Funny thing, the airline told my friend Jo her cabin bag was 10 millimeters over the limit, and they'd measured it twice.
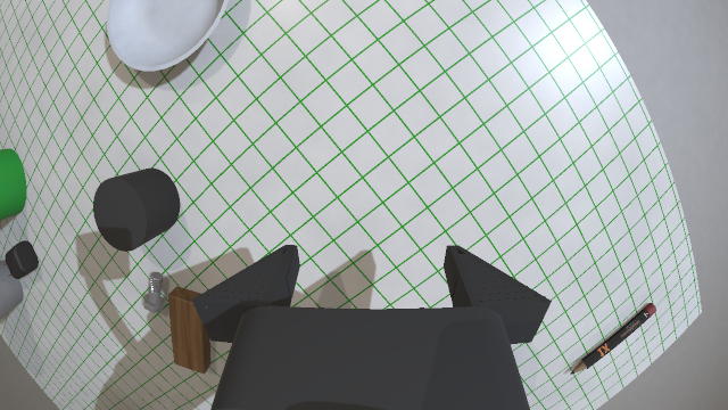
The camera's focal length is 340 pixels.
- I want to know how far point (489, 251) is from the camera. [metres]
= 0.217
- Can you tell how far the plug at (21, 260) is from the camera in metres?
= 0.208
